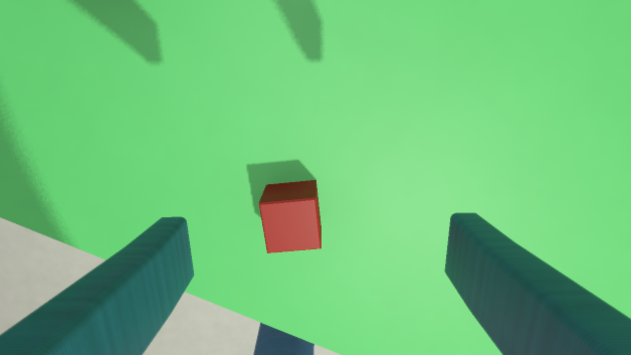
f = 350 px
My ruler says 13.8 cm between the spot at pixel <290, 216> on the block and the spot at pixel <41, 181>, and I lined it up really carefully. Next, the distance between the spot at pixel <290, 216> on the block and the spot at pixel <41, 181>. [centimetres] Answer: I get 13.8 cm.
